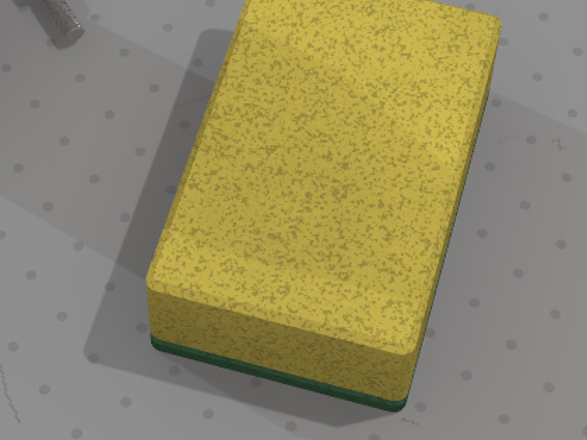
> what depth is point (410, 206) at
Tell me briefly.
It's about 51 centimetres away.
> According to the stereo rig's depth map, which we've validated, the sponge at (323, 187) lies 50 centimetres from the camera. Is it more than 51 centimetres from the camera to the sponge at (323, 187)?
no
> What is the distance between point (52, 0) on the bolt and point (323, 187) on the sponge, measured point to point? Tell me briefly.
Straight line: 11 centimetres.
